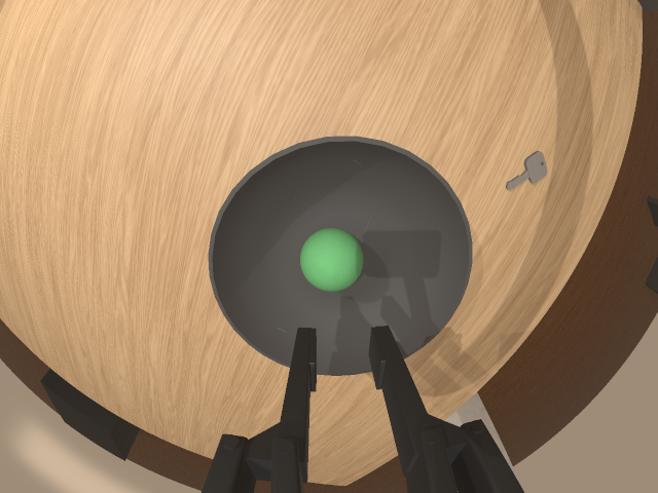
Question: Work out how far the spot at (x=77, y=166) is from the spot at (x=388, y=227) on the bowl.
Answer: 29.4cm

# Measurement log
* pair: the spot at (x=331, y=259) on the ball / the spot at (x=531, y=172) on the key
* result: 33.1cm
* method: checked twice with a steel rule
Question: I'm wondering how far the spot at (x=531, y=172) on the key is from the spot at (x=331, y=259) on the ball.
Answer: 33.1cm

